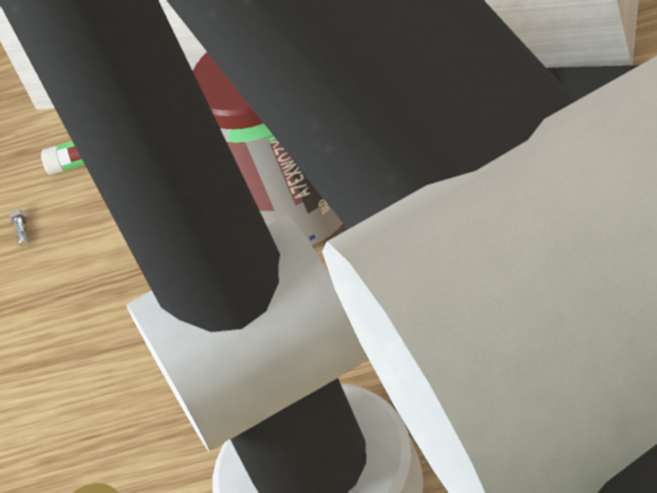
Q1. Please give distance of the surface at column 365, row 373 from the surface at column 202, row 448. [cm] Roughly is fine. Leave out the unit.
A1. 10

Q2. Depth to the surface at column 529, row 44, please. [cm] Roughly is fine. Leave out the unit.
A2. 127

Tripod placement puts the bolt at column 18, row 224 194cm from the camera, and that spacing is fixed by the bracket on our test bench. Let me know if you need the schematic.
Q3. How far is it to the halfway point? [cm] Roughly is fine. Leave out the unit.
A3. 97

